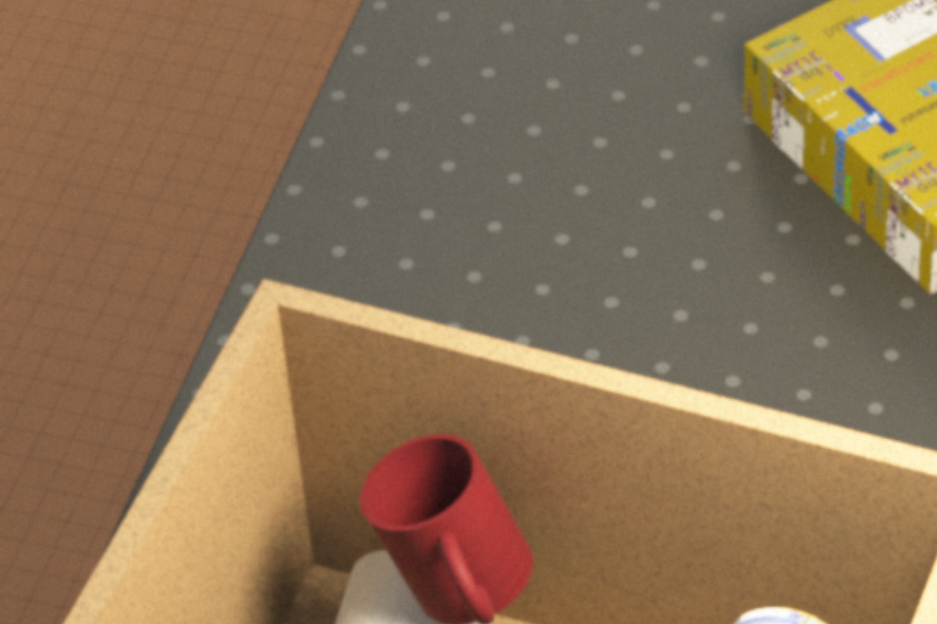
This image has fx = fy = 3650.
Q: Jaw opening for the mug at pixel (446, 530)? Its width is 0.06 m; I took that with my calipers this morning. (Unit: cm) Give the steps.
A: True size = 6.0 cm (given)
No estimate is needed, so the answer is 6.0 cm.
